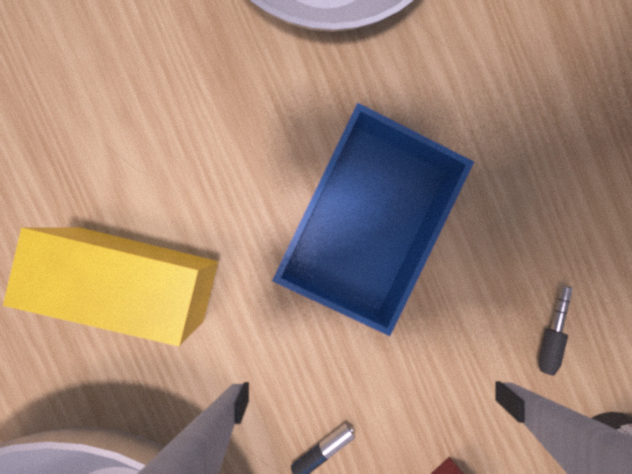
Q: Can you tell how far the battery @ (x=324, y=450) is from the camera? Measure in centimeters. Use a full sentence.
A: The distance from the camera to the battery @ (x=324, y=450) is 21.9 centimetres.
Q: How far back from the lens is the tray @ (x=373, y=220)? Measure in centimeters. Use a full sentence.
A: The camera sees the tray @ (x=373, y=220) at a depth of 22.3 centimetres.
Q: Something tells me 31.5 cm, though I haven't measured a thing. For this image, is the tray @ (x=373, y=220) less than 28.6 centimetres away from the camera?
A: yes
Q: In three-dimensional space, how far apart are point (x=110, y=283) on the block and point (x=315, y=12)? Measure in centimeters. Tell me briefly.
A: Point (x=110, y=283) on the block and point (x=315, y=12) are 19 centimetres apart.
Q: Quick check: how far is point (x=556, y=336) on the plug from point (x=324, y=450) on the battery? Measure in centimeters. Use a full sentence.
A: The segment joining point (x=556, y=336) on the plug and point (x=324, y=450) on the battery has a length of 16 centimetres.
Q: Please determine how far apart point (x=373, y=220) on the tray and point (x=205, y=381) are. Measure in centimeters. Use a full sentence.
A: As the crow flies, point (x=373, y=220) on the tray to point (x=205, y=381) is 14.6 centimetres.
